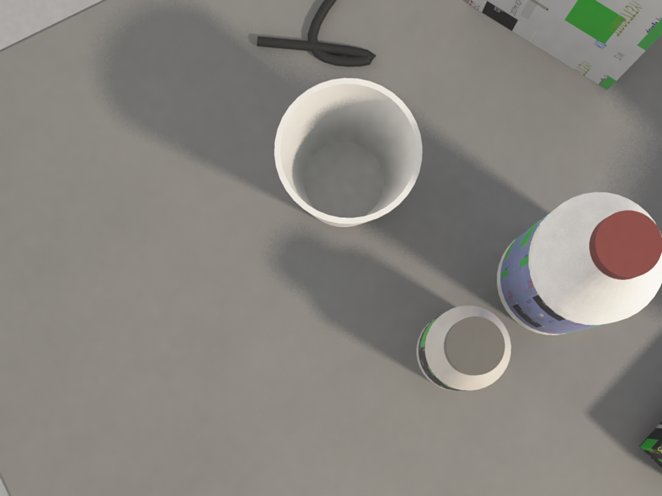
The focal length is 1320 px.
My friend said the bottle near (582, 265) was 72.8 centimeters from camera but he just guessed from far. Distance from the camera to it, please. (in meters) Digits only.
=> 0.61
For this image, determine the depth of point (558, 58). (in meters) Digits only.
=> 0.785
